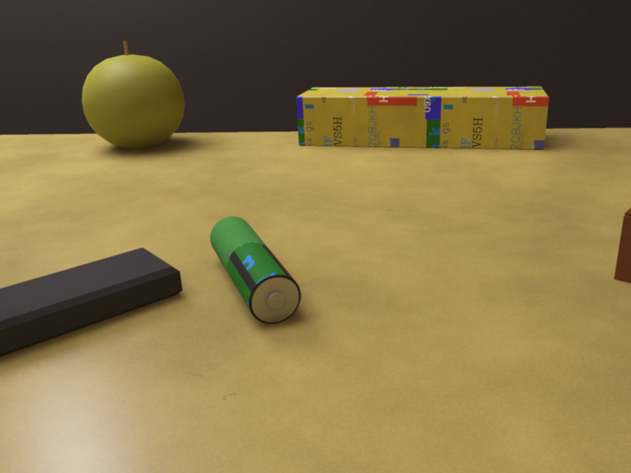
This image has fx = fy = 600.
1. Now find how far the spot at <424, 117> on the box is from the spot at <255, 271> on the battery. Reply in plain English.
approx 25.9 centimetres
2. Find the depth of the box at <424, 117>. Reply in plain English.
Close to 42.2 centimetres.
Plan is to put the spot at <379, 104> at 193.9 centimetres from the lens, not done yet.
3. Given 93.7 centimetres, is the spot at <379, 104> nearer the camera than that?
yep
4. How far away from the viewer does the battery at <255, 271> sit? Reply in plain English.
It's about 20.3 centimetres away.
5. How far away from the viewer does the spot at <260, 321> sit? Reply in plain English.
It's about 20.2 centimetres away.
